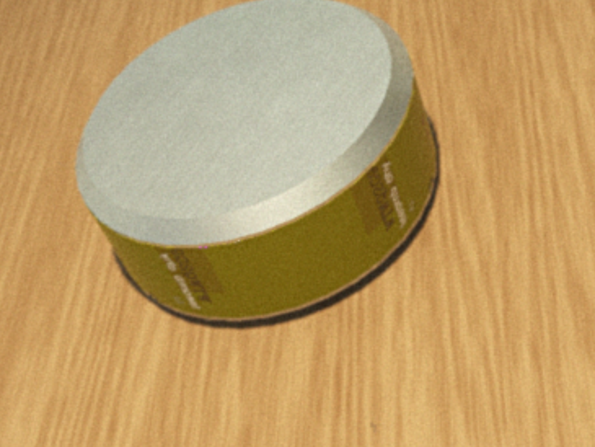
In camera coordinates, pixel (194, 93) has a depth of 253 mm.
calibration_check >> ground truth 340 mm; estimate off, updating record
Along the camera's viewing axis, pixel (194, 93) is 340 mm out.
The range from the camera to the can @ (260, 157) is 309 mm.
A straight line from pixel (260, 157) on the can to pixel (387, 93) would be 42 mm long.
